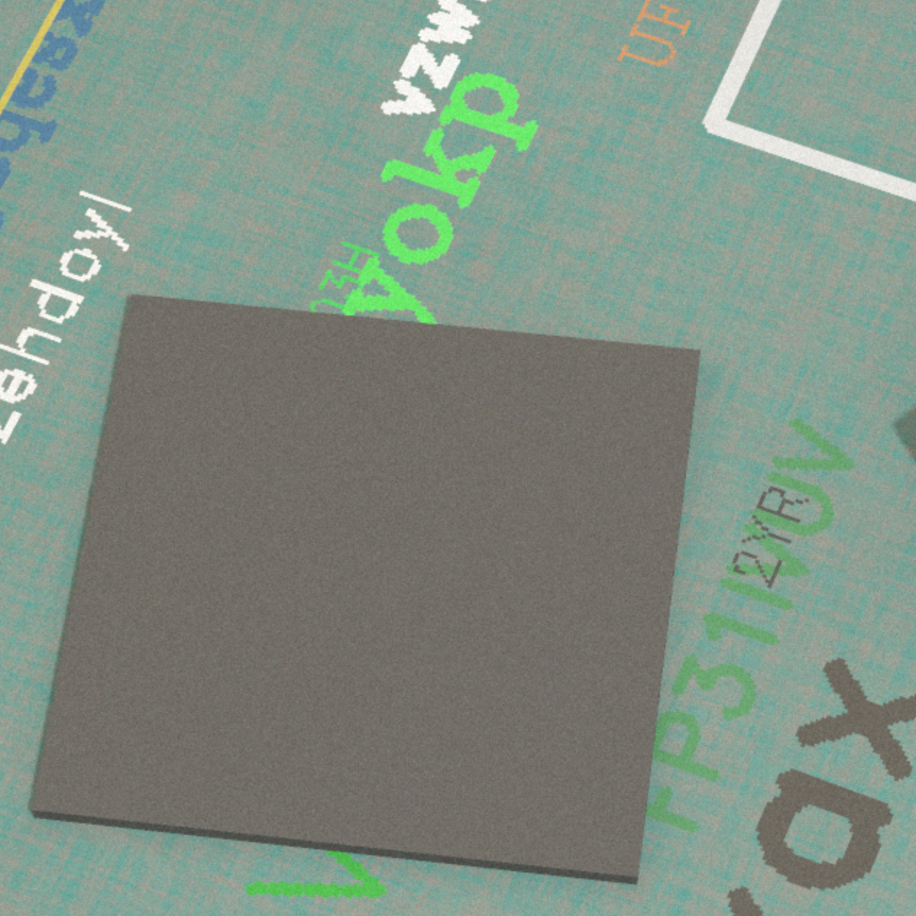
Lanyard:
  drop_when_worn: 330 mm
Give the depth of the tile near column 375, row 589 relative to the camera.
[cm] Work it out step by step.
Actual span ≈ 9.5 cm
Edges: (82, 552), (667, 617)
Apparent span = sqrt((667 - 82)^2 + (617 - 552)^2) = 589 px
Focal length ≈ 4230 px
Depth = focal length * actual span / apparent span = 4230 * 9.5 / 589 = 68.2 cm
